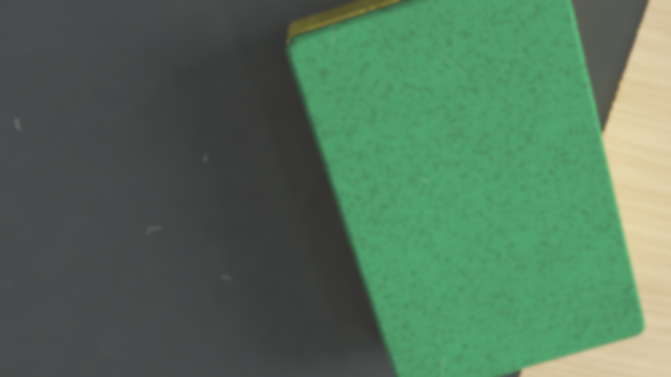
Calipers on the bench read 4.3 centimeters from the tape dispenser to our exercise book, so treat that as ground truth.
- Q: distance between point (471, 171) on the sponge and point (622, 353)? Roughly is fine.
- 9 centimeters
